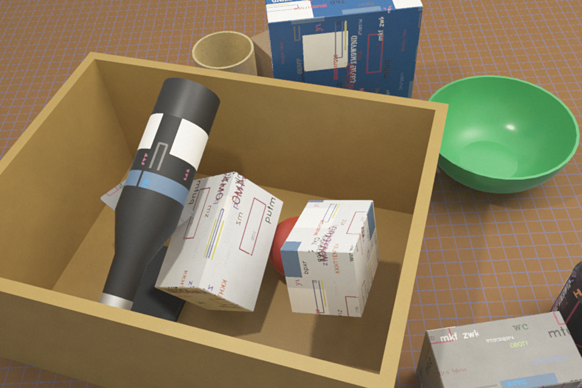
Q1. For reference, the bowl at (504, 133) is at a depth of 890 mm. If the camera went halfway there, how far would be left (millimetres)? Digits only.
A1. 445

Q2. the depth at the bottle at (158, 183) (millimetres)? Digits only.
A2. 623

